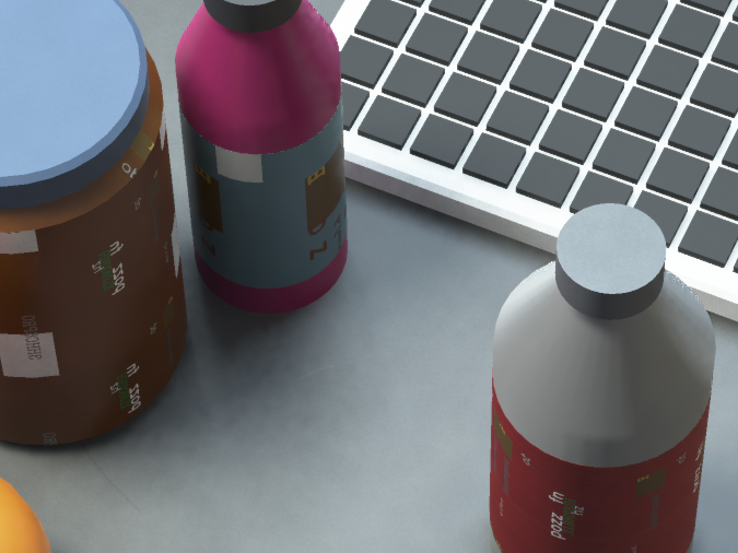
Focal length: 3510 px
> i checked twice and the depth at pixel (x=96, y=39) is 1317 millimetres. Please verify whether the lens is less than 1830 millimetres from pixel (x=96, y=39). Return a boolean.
True
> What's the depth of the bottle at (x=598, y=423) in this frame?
1265 millimetres
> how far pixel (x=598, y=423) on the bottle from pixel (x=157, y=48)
368 millimetres
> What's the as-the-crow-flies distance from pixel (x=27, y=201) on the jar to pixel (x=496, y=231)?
265 millimetres
